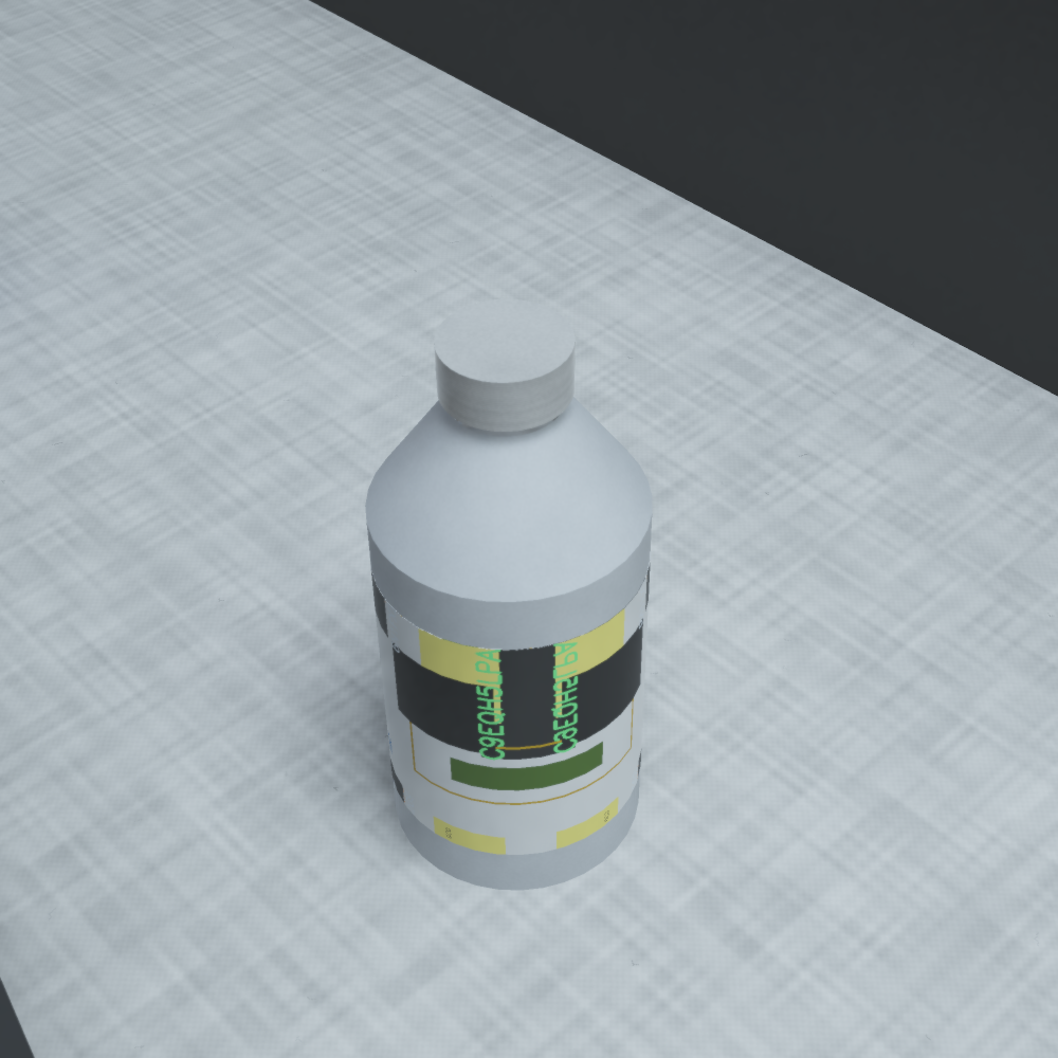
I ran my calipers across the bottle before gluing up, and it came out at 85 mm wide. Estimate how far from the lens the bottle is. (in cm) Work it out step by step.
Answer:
Physical size = 8.5 cm, as given
Endpoints: (374, 595), (648, 595)
Size in pixels = 648 - 374 = 274 px
Focal length ≈ 1740 px
Distance from the camera = focal length × physical size / size in pixels = 1740 × 8.5 / 274 = 54.0 cm
